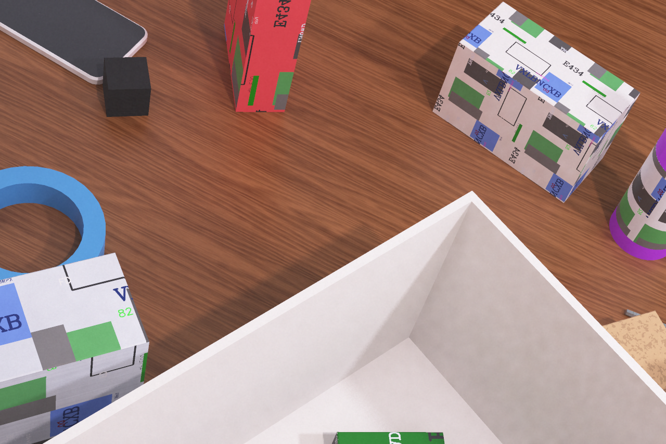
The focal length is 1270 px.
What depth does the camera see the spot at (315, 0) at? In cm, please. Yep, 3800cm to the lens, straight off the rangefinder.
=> I think there's been a mix-up: it looks like 109.8cm, not 3800cm.
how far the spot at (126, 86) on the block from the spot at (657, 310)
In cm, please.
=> It comes to 43.8cm.
